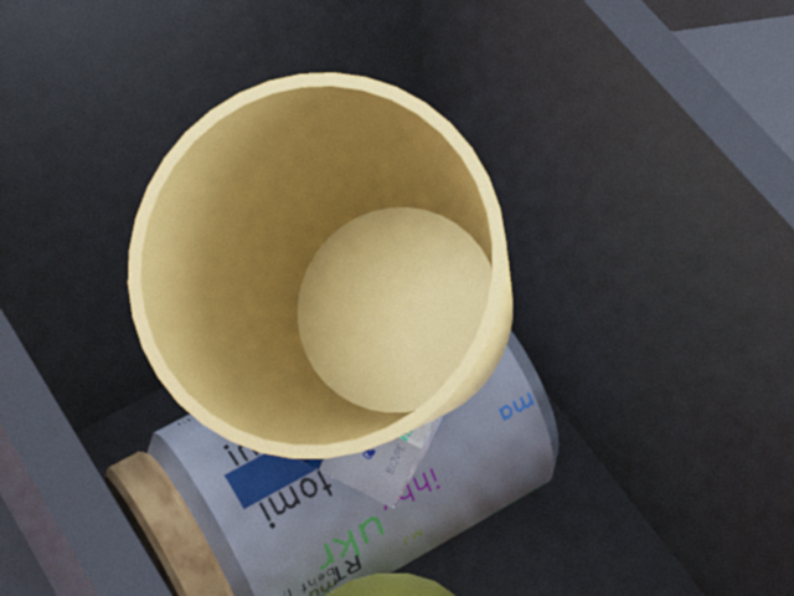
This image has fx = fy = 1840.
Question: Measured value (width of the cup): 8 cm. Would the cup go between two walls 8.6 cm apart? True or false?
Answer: True.

